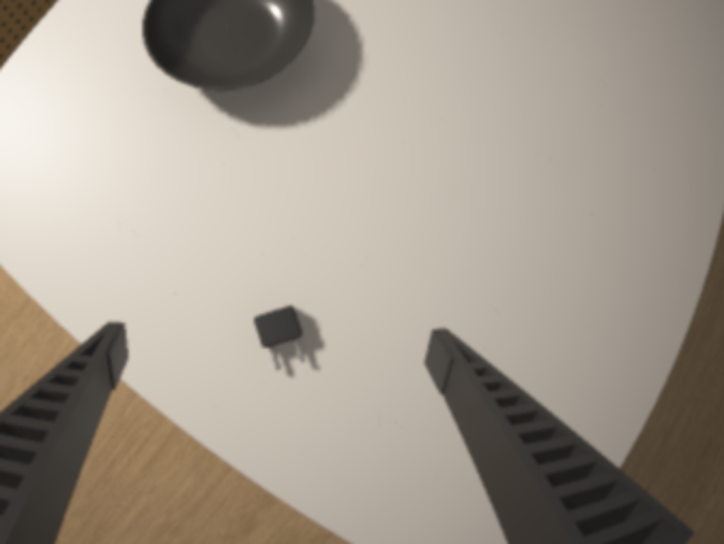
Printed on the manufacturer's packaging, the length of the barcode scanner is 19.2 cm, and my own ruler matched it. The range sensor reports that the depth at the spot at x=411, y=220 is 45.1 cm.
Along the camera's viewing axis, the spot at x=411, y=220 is 45.1 cm out.
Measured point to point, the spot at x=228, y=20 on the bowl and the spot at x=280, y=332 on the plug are 33.7 cm apart.
